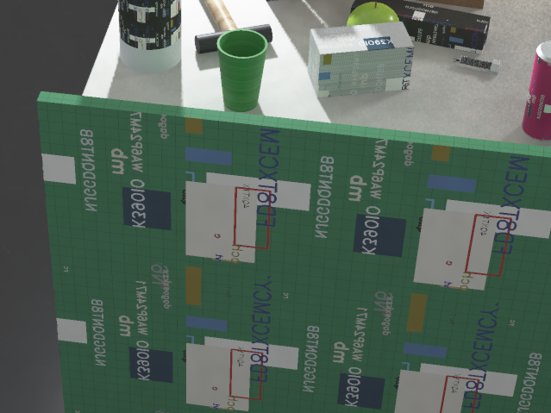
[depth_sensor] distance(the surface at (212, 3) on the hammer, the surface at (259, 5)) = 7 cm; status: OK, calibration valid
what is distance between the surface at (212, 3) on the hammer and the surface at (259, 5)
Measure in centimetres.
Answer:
According to the information above, 7 cm.
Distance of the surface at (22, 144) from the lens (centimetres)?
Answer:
That's 245 cm.
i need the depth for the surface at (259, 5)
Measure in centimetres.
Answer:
That's 183 cm.
